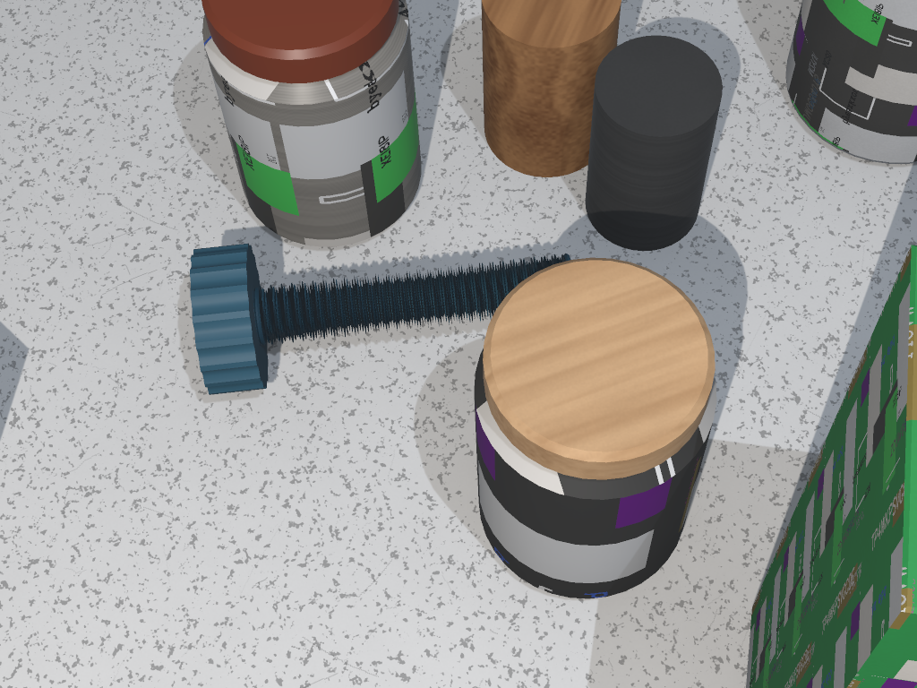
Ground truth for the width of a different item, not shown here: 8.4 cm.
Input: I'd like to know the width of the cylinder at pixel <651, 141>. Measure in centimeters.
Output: That'd be about 3.9 cm.
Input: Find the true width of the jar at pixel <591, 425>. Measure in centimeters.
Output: 6.3 cm wide.
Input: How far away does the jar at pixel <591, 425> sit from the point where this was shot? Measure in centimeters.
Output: Roughly 38.5 cm from the viewpoint.
